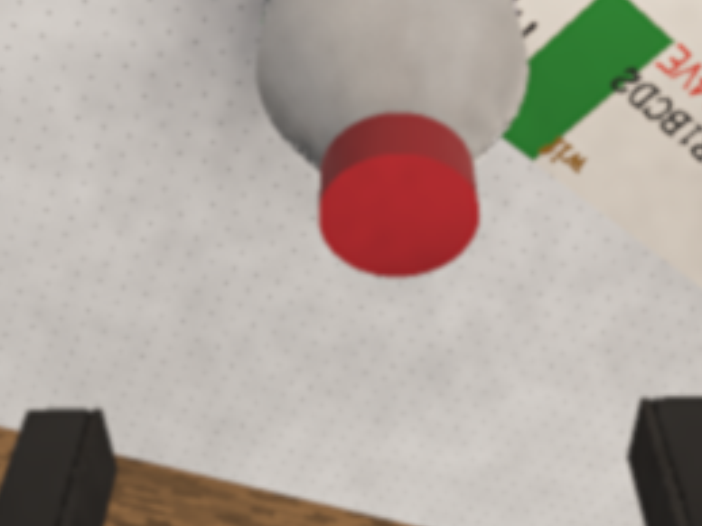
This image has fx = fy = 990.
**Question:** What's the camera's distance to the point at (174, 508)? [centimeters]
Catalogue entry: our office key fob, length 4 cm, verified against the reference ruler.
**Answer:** It's about 167.2 cm away.

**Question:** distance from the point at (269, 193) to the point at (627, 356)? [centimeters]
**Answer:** Straight line: 18.3 cm.

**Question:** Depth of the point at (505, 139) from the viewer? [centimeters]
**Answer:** 36.3 cm, roughly.

